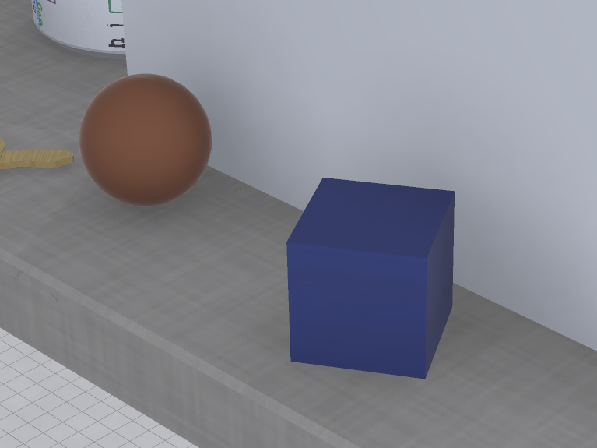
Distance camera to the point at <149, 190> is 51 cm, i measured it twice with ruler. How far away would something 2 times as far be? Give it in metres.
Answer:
1.02
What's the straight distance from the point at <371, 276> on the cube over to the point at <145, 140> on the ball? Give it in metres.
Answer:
0.101
